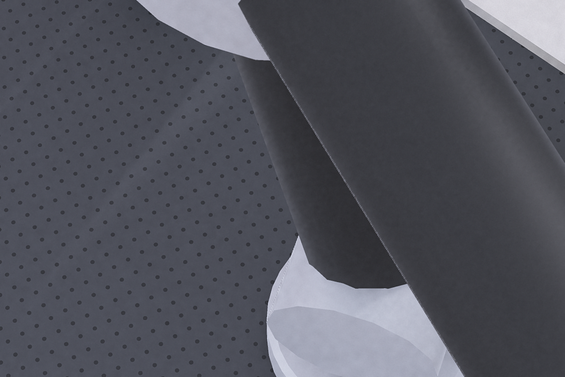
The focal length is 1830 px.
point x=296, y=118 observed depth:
76 cm
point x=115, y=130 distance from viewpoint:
111 cm
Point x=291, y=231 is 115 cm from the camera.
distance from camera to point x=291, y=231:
115 cm
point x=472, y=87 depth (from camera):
67 cm
